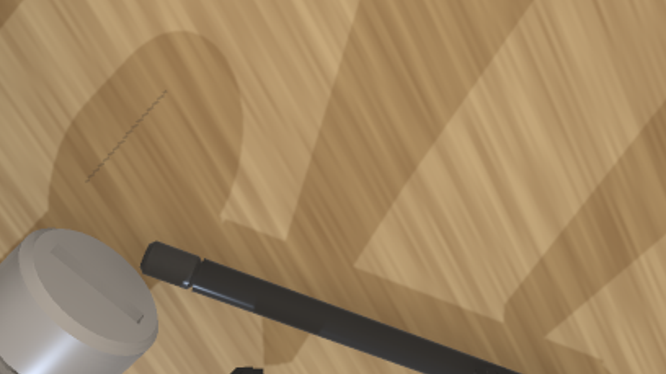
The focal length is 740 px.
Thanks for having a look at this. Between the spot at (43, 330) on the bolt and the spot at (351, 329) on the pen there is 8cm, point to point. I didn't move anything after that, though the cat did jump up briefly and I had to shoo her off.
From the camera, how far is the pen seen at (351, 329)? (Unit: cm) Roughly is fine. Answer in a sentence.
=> The pen seen at (351, 329) has a depth from the camera of 21cm.
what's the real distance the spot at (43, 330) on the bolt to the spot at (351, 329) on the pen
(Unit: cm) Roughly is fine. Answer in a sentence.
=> Between the spot at (43, 330) on the bolt and the spot at (351, 329) on the pen, the distance is 8cm.
